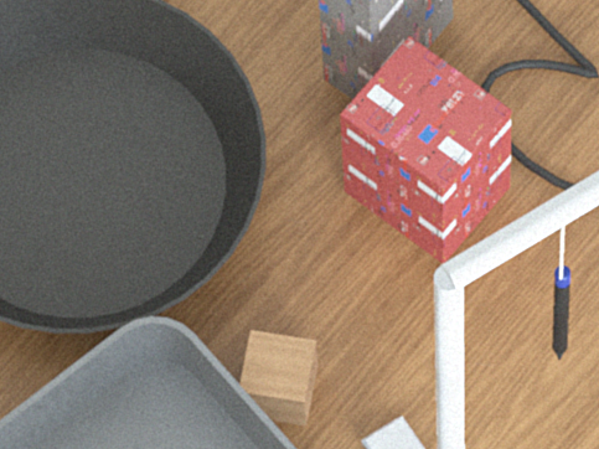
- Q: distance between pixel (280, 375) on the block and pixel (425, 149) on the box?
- 17 centimeters
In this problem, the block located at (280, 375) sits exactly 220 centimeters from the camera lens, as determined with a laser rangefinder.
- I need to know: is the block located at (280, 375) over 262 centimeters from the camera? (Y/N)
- N
